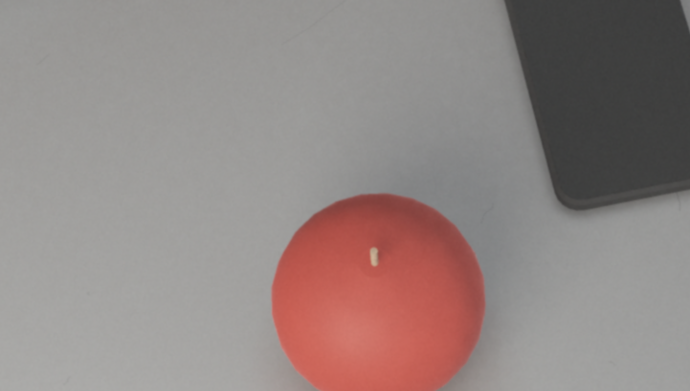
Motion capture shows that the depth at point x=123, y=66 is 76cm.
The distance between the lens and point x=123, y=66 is 76cm.
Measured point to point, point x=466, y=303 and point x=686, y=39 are 16.8cm apart.
